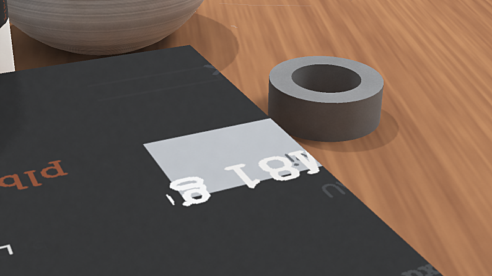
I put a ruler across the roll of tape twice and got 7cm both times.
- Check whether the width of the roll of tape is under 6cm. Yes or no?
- no
